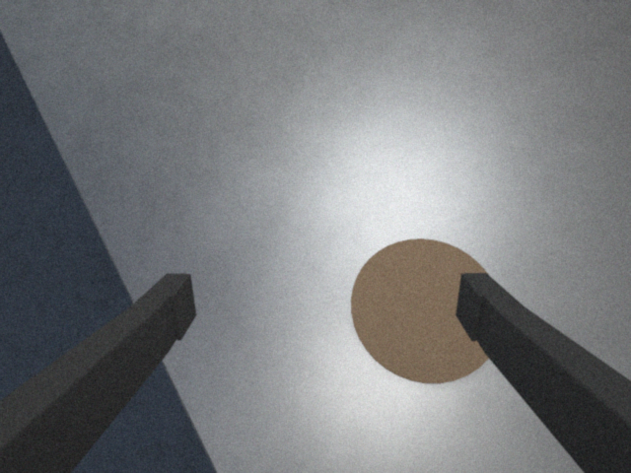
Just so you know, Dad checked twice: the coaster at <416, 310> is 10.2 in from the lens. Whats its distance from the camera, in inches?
10.2 in
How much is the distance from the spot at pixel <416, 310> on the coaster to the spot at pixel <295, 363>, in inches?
~3.7 in
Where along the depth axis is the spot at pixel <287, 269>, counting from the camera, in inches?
~11.4 in
